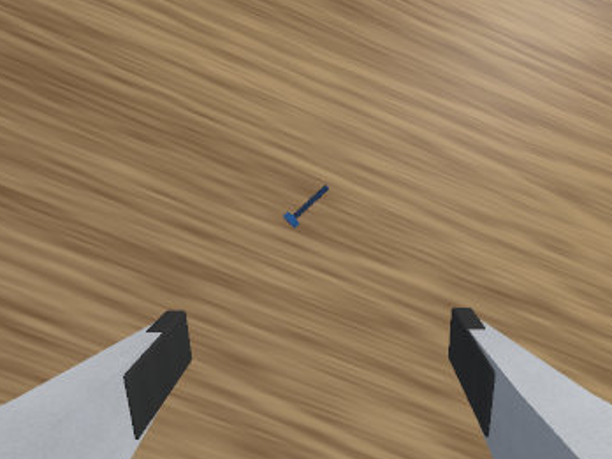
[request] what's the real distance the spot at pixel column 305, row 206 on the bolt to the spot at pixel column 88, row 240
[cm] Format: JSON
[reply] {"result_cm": 8.8}
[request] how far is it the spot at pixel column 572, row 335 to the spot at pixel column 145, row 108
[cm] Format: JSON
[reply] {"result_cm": 21.6}
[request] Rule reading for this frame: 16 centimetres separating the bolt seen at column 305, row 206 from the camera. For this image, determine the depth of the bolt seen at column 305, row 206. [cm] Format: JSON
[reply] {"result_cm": 16}
